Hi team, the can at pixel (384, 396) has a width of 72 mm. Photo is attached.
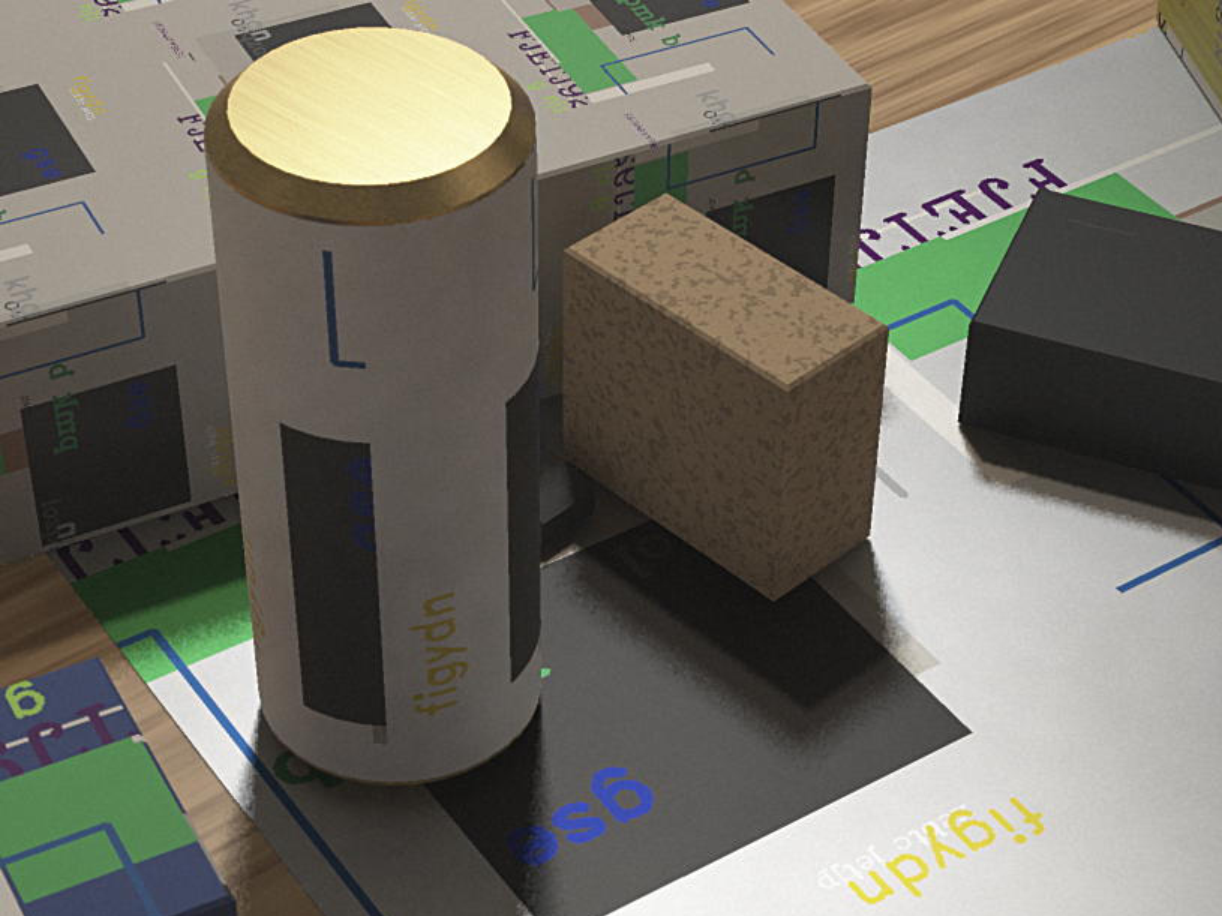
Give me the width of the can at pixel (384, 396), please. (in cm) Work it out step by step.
Physical size ≈ 7.2 cm (from the question)
There's nothing to calculate: the width is 7.2 cm.
